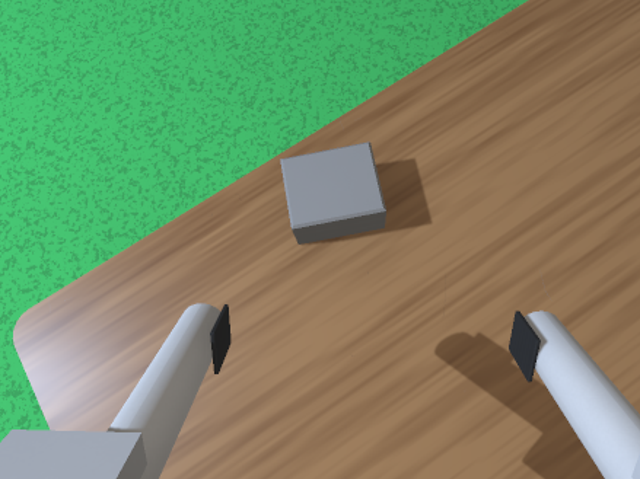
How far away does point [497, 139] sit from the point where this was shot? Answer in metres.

0.246 meters

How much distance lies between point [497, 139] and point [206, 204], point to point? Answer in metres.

0.162 meters

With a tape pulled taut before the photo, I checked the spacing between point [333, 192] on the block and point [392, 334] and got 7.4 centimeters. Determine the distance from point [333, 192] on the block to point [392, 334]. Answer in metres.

0.074 meters

